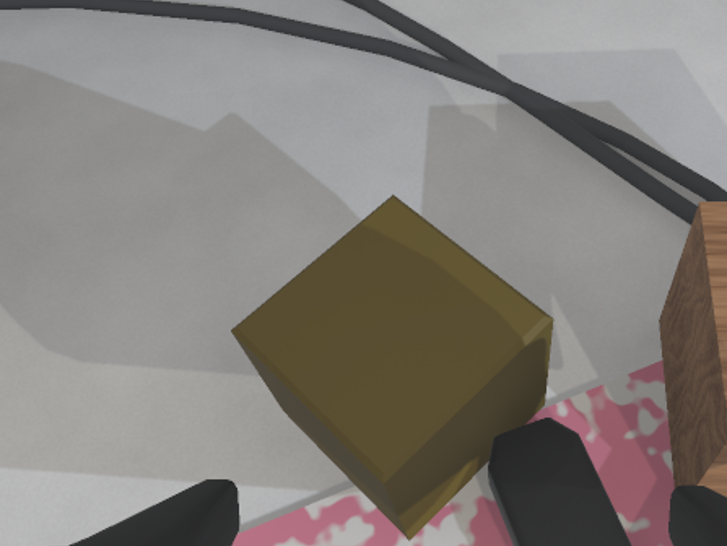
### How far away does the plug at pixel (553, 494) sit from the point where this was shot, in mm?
I'd estimate 153 mm.

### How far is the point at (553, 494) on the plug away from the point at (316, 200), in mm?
Estimated: 109 mm.

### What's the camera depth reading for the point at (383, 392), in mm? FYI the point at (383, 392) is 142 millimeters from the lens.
From what you told me, 142 mm.

